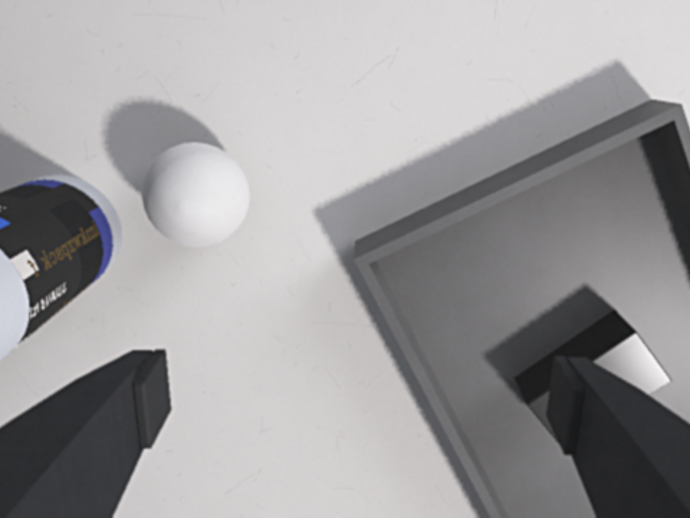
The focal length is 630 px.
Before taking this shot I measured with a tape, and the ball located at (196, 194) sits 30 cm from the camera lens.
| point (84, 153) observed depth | 34.8 cm |
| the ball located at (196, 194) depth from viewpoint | 30 cm |
